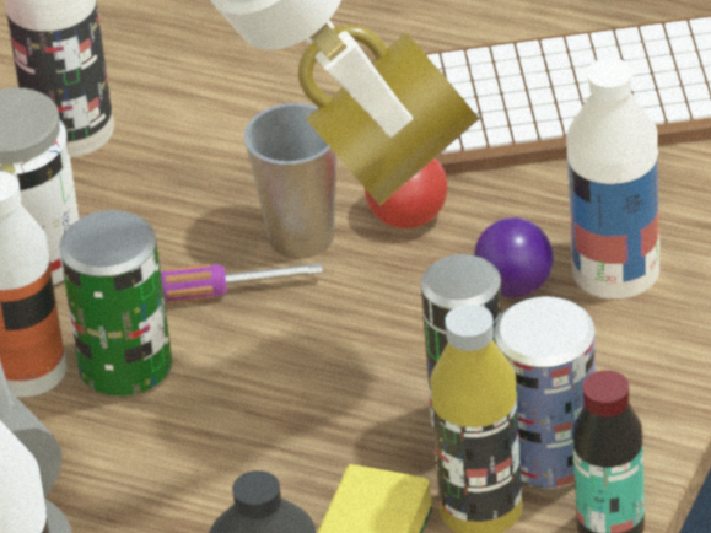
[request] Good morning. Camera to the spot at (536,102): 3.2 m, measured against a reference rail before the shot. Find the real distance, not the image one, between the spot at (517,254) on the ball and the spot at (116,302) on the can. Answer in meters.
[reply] 0.31
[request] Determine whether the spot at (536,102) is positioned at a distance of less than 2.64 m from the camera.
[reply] No
